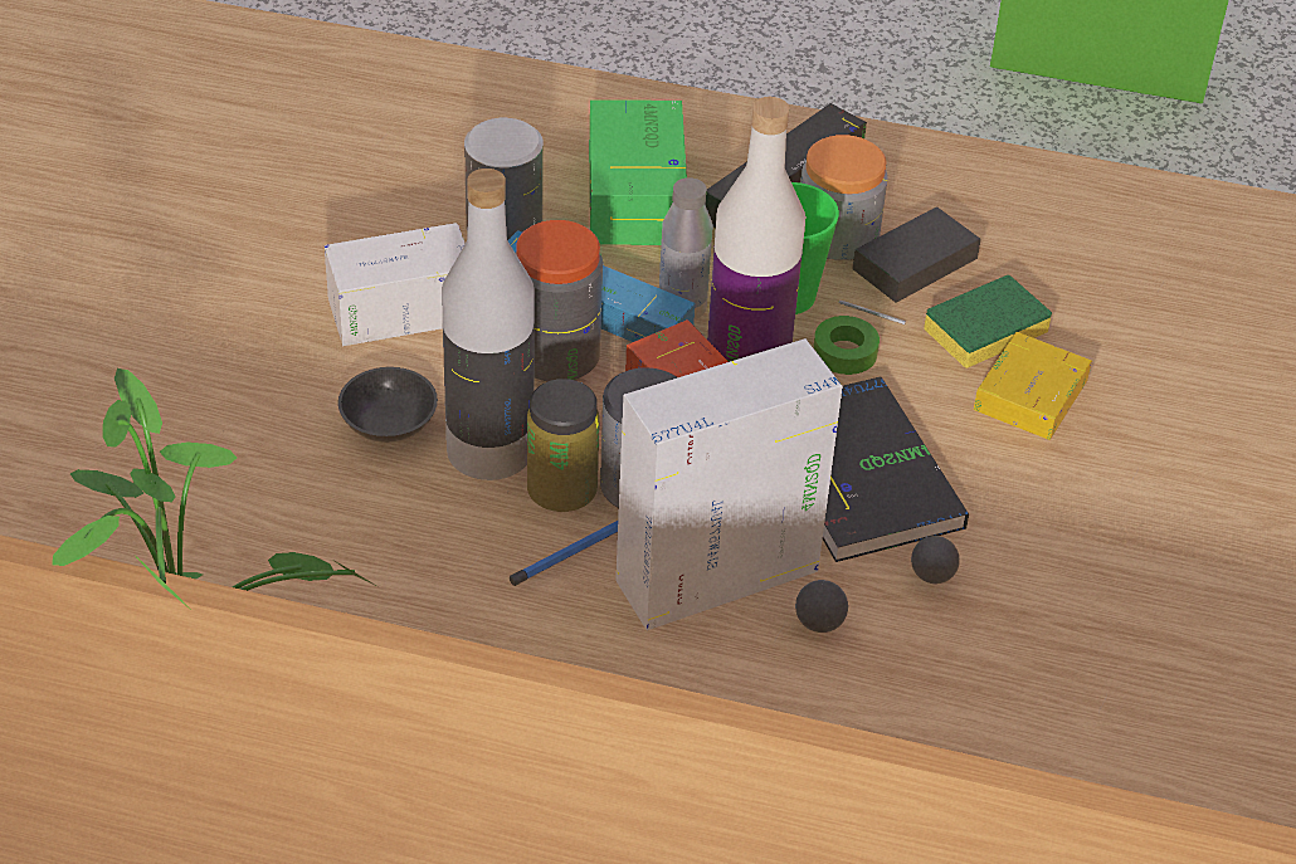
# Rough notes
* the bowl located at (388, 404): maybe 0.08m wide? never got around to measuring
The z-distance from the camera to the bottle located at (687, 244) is 2.08m.
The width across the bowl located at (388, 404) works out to 0.09m.
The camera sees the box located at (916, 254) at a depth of 2.18m.
